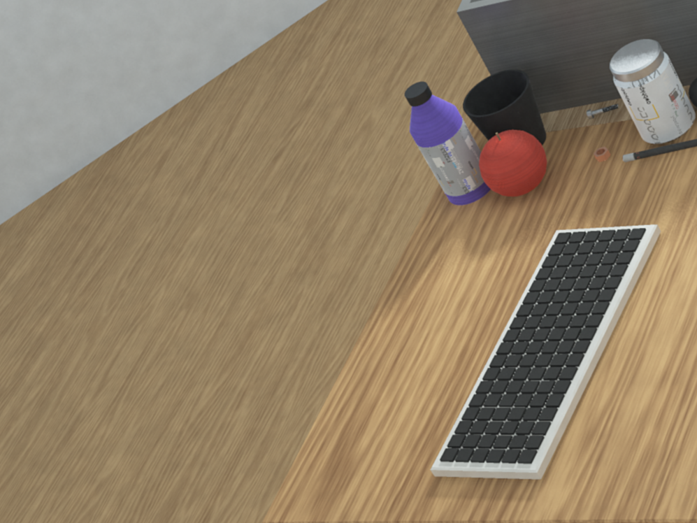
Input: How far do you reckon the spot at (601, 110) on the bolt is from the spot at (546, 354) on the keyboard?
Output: 43 cm
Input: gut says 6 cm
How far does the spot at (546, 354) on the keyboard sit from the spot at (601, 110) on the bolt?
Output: 43 cm
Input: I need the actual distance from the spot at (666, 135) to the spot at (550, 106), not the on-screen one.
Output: 21 cm
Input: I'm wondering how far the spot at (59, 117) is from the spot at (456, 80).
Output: 102 cm
